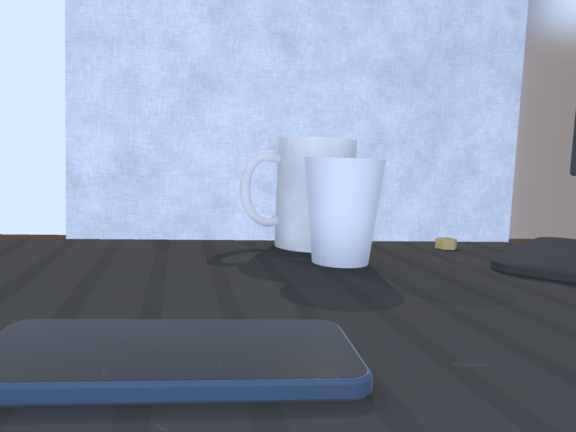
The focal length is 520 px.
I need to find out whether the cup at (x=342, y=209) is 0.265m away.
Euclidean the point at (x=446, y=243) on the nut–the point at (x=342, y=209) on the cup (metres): 0.173
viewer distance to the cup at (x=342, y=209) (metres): 0.4
